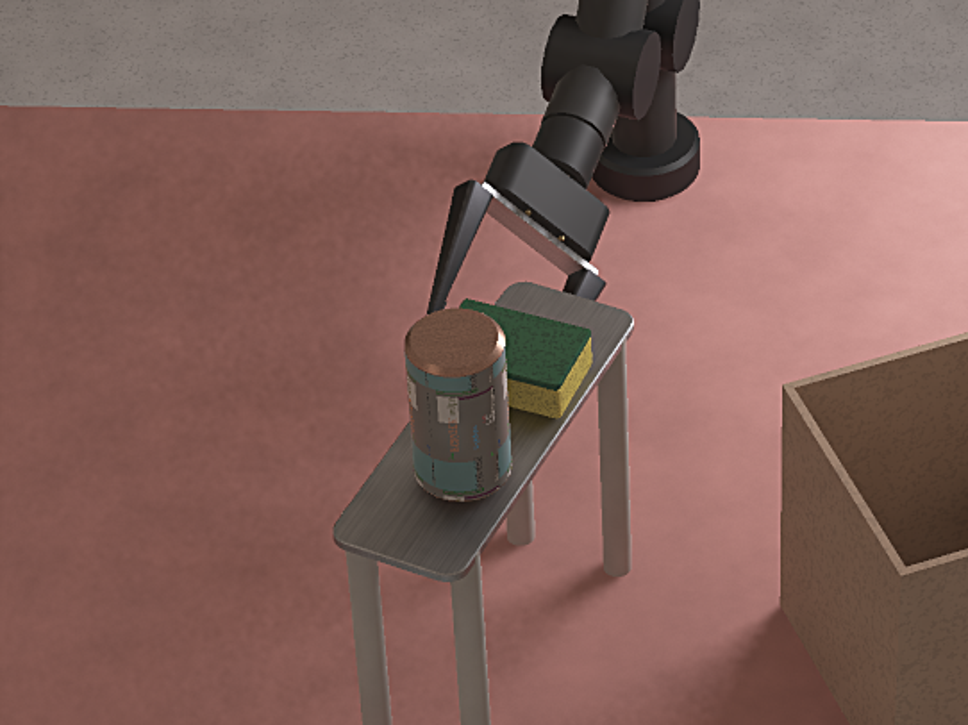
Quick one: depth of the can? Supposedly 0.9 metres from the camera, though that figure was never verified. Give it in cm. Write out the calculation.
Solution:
Physical span: about 13.3 cm
Edge pixels: (452, 309), (464, 501)
Span in the image = sqrt((464 - 452)^2 + (501 - 309)^2) = 192 px
Focal length: about 3970 px
Distance = focal length * physical span / span in the image = 3970 * 13.3 / 192 = 275.0 cm
